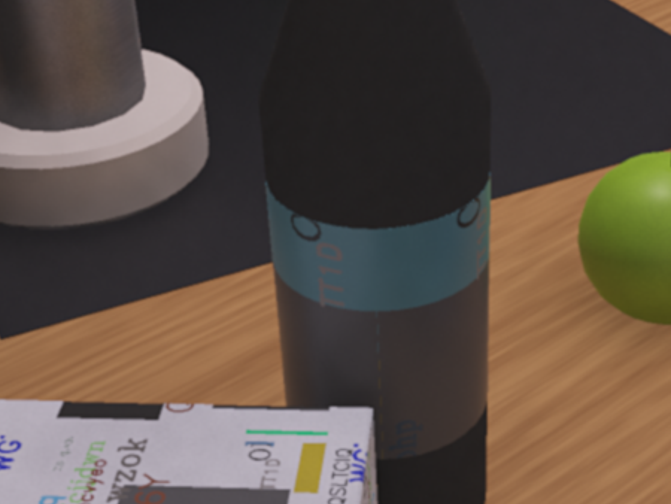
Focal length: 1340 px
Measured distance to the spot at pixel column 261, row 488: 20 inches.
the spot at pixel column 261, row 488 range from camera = 20 inches
